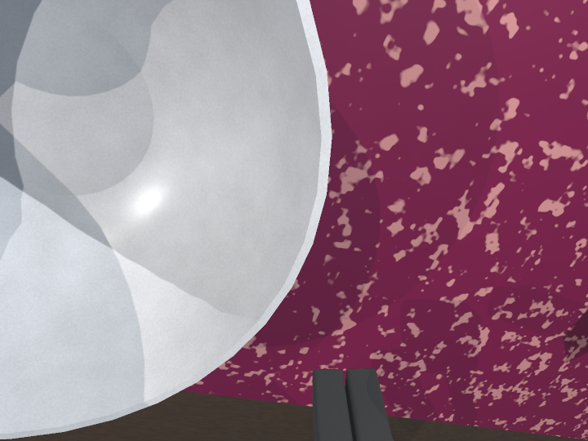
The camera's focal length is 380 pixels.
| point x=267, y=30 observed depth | 0.115m. |
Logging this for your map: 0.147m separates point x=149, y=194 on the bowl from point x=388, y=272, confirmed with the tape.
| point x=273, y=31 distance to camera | 0.112m. |
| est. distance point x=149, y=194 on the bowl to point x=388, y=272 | 0.147m. |
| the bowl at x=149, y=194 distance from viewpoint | 0.18m. |
